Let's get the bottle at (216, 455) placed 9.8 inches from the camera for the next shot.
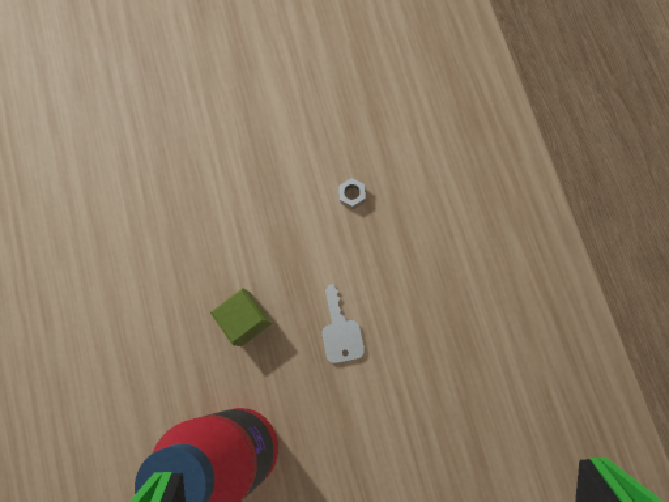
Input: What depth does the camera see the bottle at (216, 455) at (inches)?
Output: Roughly 10.4 inches.
